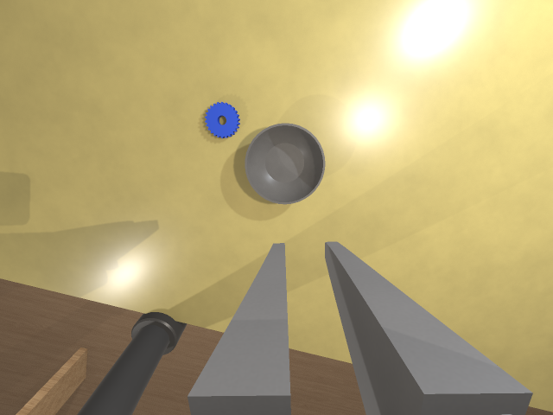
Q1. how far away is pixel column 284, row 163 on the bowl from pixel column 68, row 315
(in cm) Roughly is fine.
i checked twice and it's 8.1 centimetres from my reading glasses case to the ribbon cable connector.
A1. approx. 198 centimetres

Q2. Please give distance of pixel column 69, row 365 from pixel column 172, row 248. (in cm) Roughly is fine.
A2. approx. 181 centimetres

